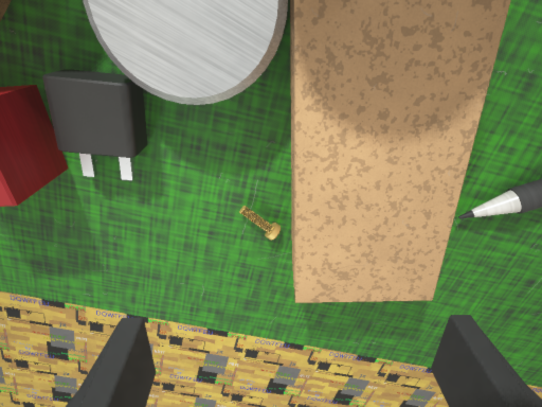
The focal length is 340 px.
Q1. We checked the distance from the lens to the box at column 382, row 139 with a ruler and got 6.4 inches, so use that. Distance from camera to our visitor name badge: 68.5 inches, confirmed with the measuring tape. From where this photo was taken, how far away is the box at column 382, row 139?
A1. 6.4 inches

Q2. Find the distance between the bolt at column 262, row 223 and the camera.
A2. 9.1 inches

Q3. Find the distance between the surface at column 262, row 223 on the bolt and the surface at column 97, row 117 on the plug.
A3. 4.6 inches

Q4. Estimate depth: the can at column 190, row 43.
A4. 6 inches

